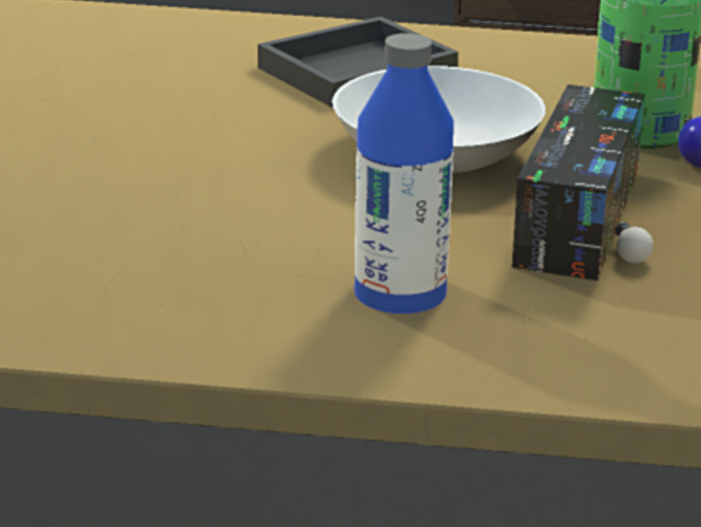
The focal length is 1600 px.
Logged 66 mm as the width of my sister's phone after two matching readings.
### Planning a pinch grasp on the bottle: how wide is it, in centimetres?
Maybe 6.2 cm.

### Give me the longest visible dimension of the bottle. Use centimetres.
About 18.9 cm.

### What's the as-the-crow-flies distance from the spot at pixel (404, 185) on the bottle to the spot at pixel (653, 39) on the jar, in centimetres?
About 35.2 cm, straight-line.

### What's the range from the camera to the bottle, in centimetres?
The depth is 104.3 cm.

